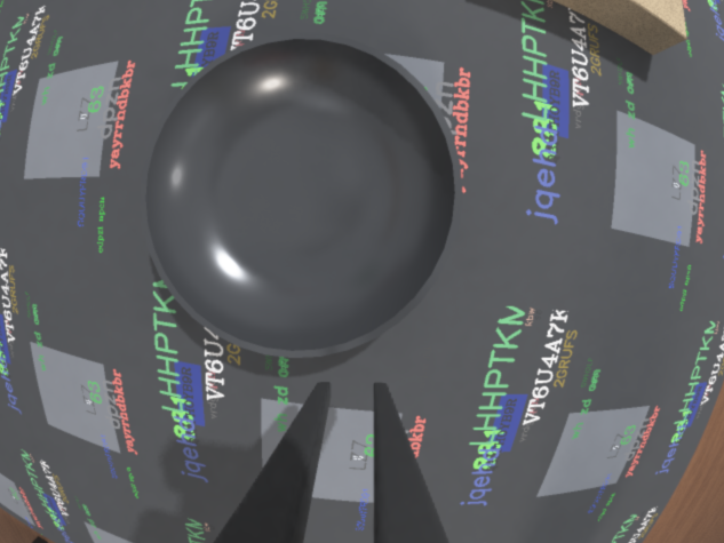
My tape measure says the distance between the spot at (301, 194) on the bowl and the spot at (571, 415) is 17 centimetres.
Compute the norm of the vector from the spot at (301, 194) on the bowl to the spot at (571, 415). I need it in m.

0.17 m.

